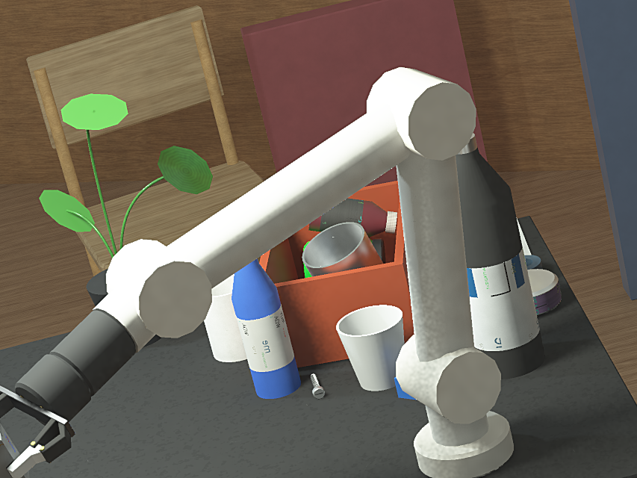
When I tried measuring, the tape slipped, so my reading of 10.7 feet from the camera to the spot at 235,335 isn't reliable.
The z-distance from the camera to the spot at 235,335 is 9.4 feet.
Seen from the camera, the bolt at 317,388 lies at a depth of 8.9 feet.
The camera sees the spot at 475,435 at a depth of 8 feet.
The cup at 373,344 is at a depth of 8.7 feet.
